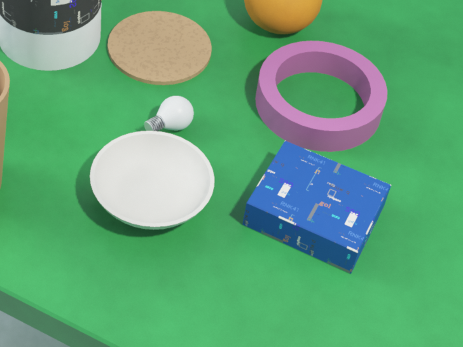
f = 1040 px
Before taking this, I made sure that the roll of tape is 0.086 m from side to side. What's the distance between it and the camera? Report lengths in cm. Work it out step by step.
Physical size = 8.6 cm (from the question)
Opposite edges: (259, 78), (382, 113)
Apparent size = sqrt((382 - 259)**2 + (113 - 78)**2) = 128 px
Depth = focal length * physical size / apparent size = 1040 * 8.6 / 128 = 69.9 cm
